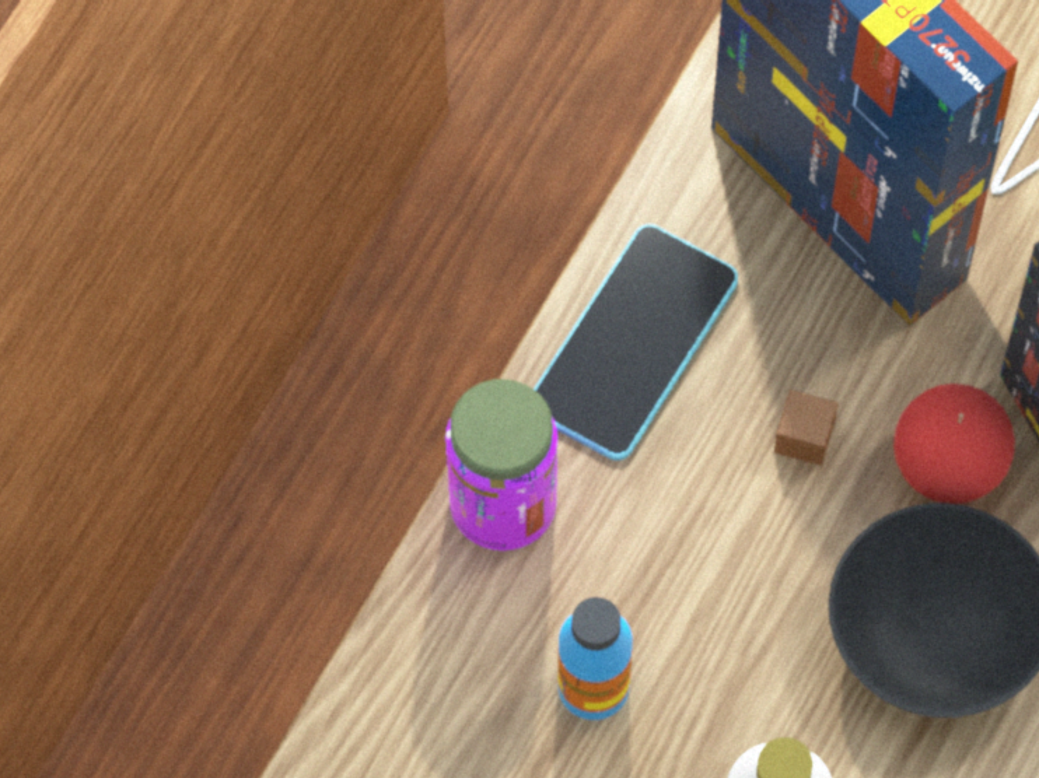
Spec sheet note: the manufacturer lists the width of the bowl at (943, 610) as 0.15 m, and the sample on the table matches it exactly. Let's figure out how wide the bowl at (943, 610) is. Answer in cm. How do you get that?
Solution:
Actual span = 15.0 cm, as given
No estimate is needed, so the answer is 15.0 cm.
